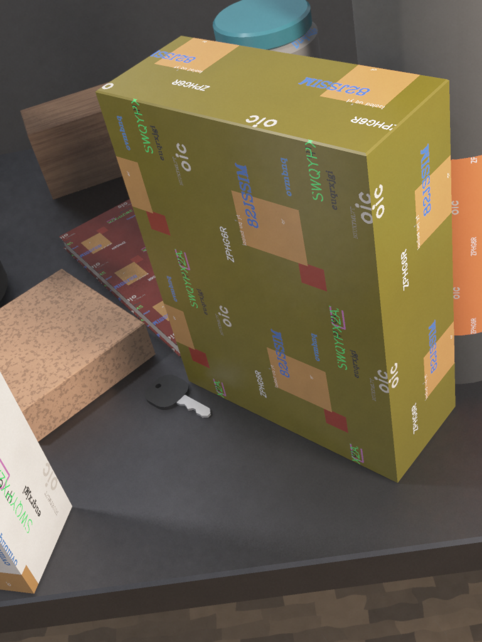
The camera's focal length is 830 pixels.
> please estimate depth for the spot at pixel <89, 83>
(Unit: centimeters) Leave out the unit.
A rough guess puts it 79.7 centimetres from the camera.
113.6
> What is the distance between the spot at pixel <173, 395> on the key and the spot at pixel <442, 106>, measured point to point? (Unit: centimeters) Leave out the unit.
25.8
